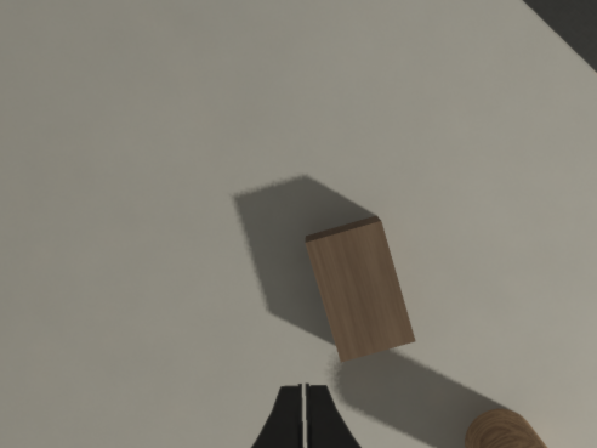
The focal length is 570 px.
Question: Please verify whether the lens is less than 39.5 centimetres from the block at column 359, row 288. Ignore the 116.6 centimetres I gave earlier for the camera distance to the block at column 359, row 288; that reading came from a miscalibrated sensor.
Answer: Yes

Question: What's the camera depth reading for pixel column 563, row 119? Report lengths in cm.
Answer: Roughly 27.2 centimetres

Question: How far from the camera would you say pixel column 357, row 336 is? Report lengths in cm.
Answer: Roughly 27 centimetres

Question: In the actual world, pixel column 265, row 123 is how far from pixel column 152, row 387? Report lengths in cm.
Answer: Roughly 14.6 centimetres

